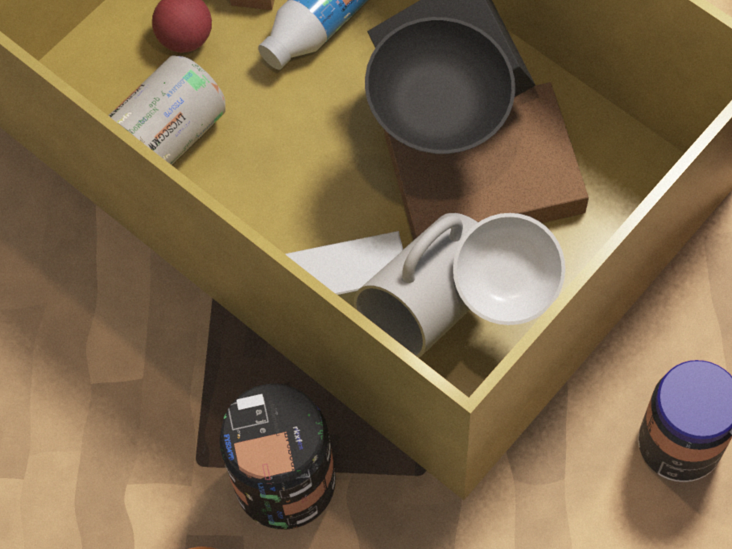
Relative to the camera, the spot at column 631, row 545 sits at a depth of 135cm.
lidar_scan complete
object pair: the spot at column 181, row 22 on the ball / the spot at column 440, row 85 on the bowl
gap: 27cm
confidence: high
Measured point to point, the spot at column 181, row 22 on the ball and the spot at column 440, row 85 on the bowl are 27cm apart.
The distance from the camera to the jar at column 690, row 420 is 127cm.
